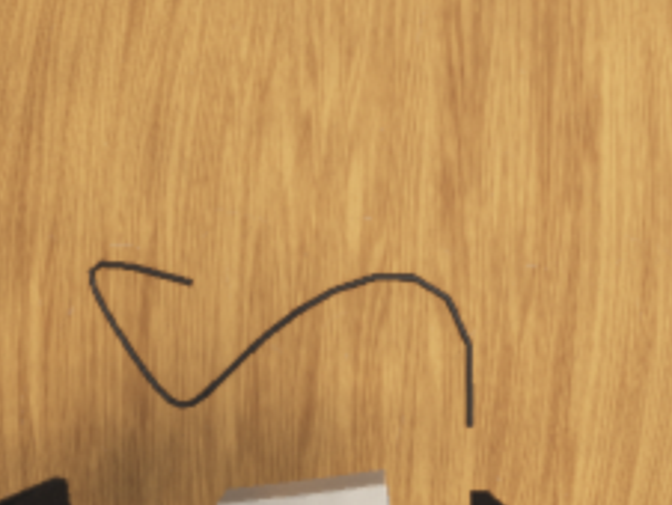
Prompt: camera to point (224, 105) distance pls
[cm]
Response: Approximately 26.3 centimetres.

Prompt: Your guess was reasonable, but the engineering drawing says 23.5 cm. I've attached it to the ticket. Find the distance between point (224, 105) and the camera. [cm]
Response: 23.5 centimetres.

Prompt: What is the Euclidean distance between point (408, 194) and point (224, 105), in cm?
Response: Approximately 8.2 centimetres.

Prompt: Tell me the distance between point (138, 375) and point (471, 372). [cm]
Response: Approximately 13.3 centimetres.

